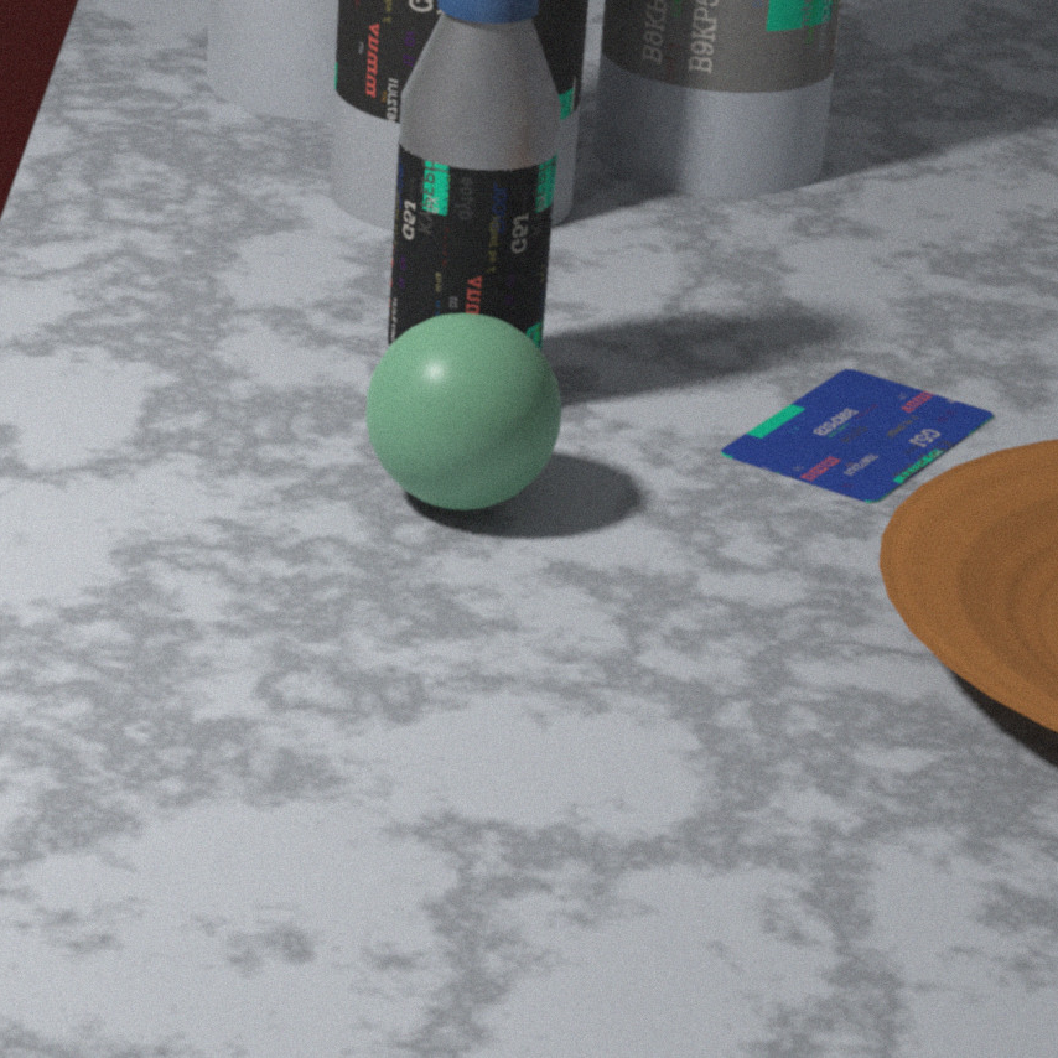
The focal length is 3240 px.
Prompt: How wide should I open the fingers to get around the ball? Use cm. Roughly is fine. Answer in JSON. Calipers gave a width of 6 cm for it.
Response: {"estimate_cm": 6}

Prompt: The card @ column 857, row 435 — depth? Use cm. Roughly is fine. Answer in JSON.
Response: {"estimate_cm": 110}

